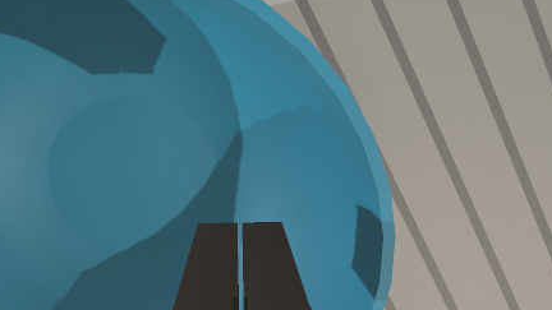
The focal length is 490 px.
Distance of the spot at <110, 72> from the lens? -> 15.9 centimetres
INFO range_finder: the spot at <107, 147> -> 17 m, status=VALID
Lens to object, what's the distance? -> Roughly 16.9 centimetres. The 17 m figure must have the wrong number or unit.
